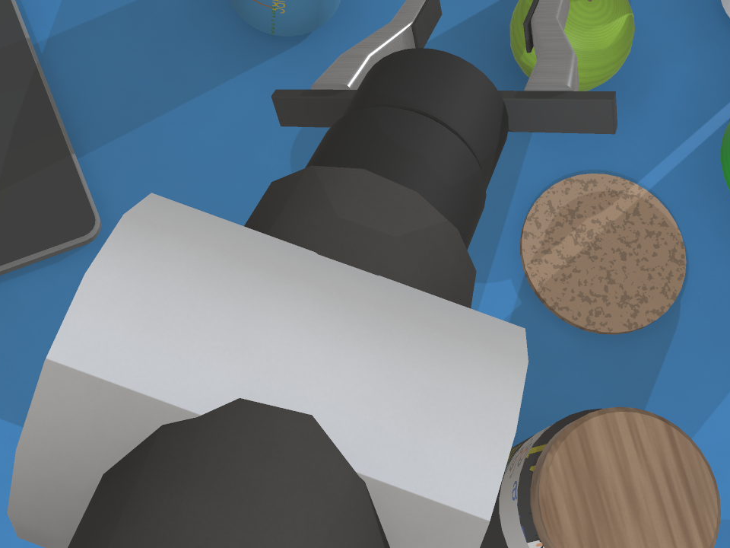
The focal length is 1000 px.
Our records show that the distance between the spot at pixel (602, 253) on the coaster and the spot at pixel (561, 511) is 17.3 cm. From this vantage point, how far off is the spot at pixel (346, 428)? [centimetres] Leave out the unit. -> 18.6
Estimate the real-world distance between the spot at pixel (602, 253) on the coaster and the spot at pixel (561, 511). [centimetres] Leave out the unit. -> 17.3
